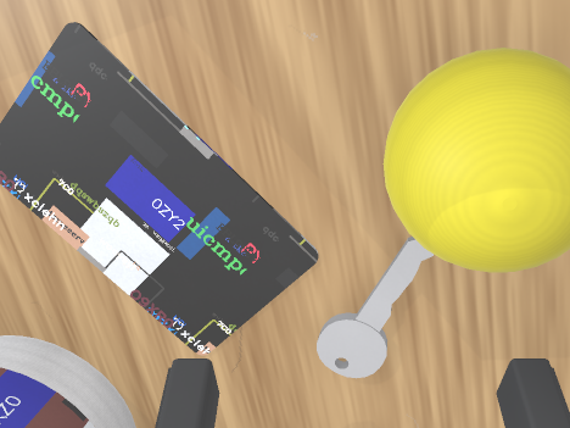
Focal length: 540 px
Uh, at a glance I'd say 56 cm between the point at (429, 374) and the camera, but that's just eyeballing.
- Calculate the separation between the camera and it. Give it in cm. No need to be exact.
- 15 cm
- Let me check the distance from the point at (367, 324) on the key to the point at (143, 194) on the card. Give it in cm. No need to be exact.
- 7 cm
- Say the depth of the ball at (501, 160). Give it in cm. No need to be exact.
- 8 cm
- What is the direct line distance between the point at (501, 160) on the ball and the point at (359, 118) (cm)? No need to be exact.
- 5 cm
